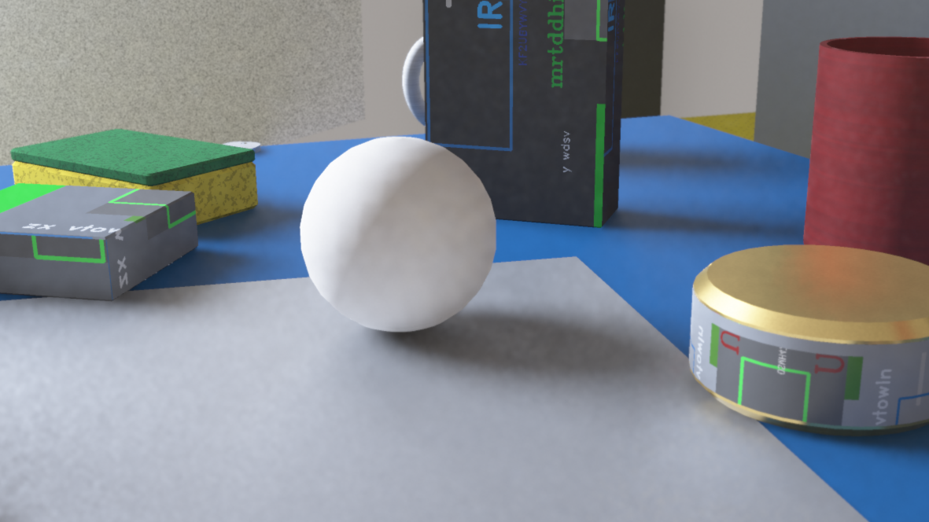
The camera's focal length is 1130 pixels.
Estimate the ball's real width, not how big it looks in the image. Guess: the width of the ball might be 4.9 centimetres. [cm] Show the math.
Distance ≈ 38.5 cm
Edge pixels: (300, 234), (495, 234)
Span in pixels = 495 − 300 = 195 px
Actual span = distance × span in pixels ÷ focal length = 38.5 × 195 ÷ 1130 = 6.6 cm
